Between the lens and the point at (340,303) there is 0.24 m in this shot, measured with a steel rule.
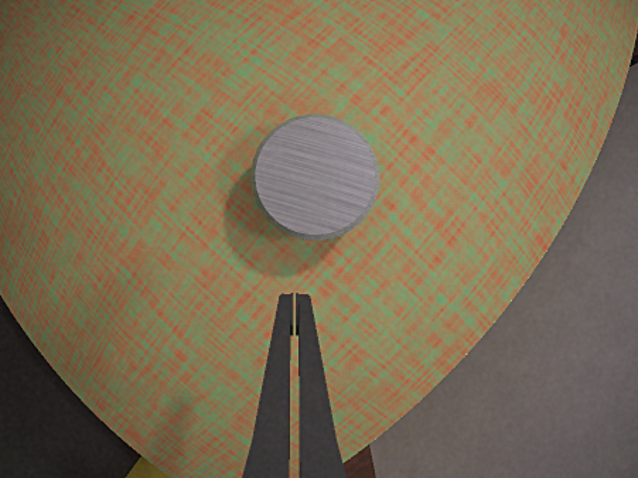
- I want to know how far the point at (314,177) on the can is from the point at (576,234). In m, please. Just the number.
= 0.761
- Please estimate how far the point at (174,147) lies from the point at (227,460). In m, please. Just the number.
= 0.311
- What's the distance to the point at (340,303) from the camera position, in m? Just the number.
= 0.24
